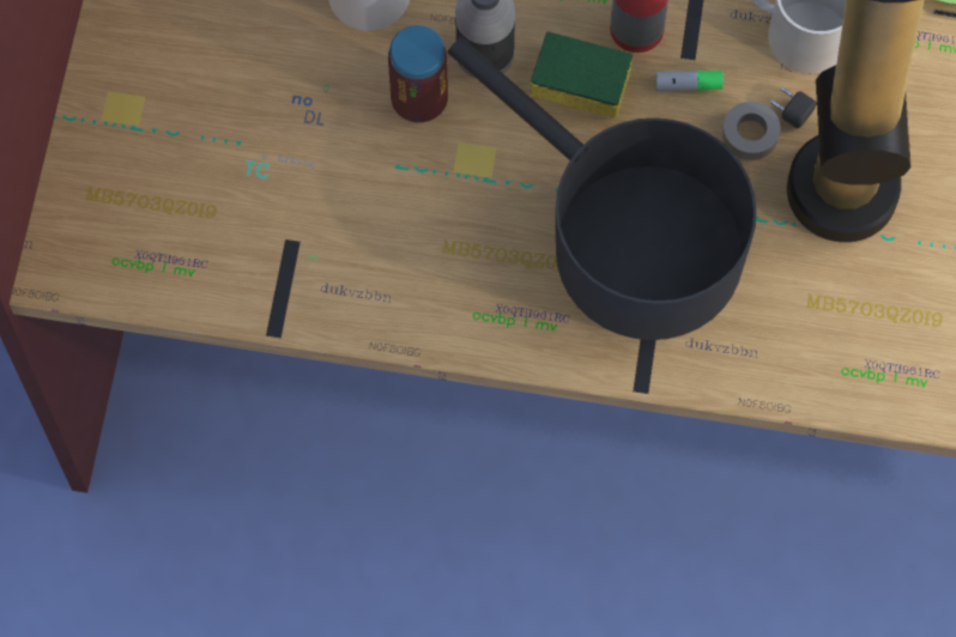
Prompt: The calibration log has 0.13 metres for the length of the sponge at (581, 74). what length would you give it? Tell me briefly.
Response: According to the information above, 0.13 metres.

